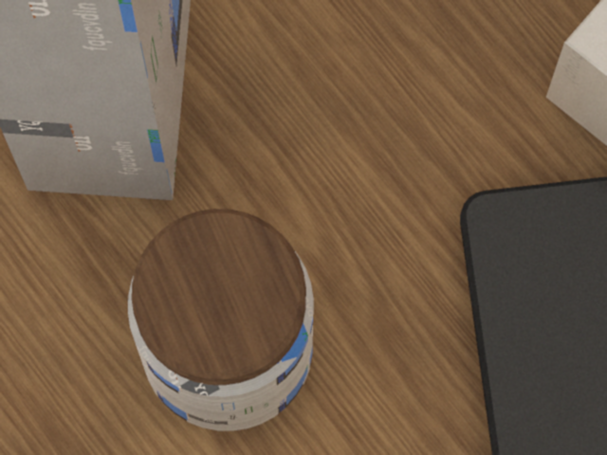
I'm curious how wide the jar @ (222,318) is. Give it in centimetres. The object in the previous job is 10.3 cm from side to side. 6.1 cm.
